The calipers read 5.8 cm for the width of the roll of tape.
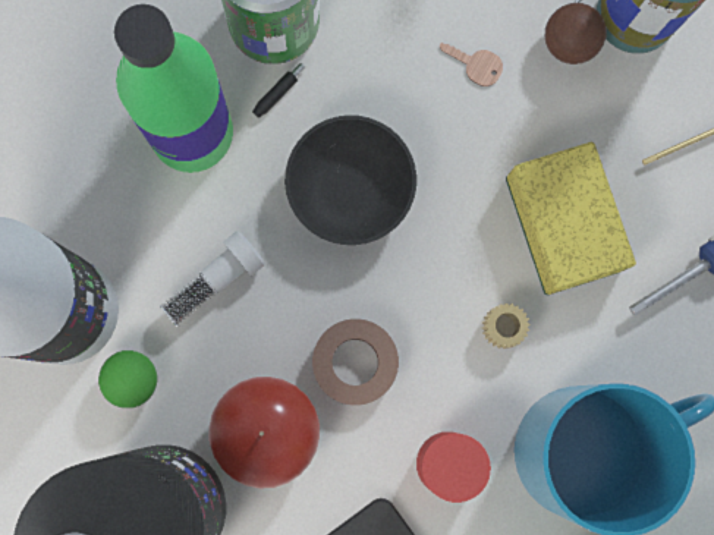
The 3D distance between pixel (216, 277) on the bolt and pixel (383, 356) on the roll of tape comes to 12.6 cm.
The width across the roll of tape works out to 5.8 cm.
